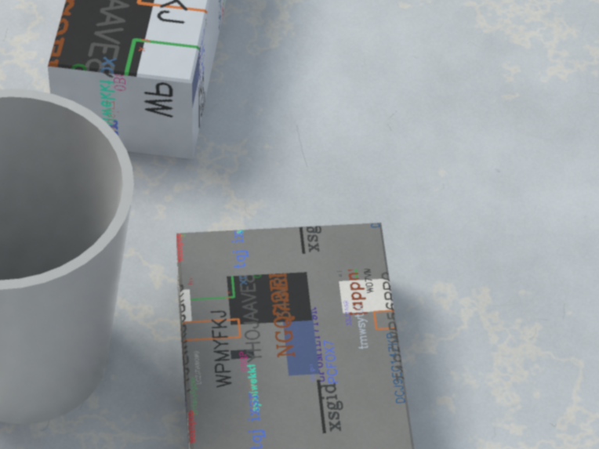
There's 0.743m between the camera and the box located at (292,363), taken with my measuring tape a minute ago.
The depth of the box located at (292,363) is 0.743m.
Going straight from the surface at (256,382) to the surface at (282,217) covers 0.112m.
